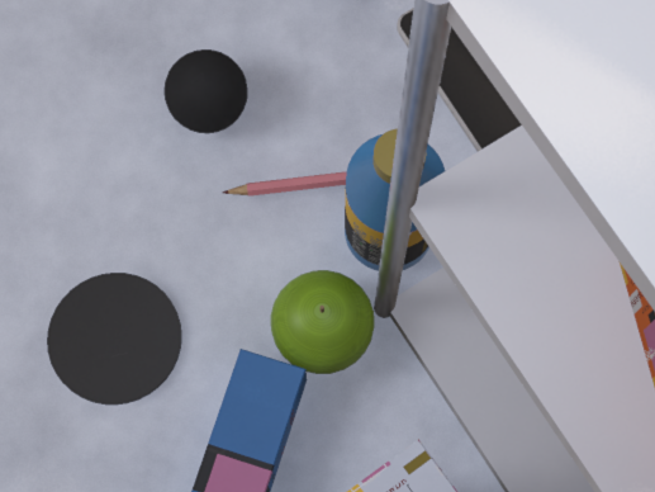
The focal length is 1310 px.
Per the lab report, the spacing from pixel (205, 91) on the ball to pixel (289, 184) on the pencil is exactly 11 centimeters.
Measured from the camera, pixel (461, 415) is 108.2 centimeters away.
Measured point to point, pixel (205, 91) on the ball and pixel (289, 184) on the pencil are 11 centimeters apart.
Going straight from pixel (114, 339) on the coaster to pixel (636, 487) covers 49.7 centimeters.
